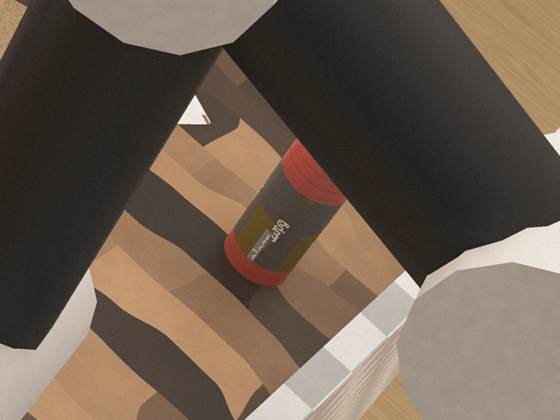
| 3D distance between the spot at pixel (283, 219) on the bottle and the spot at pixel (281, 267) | 4 centimeters |
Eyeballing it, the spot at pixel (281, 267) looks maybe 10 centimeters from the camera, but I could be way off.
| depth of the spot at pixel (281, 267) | 111 centimeters |
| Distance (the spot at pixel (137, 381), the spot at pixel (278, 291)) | 16 centimeters |
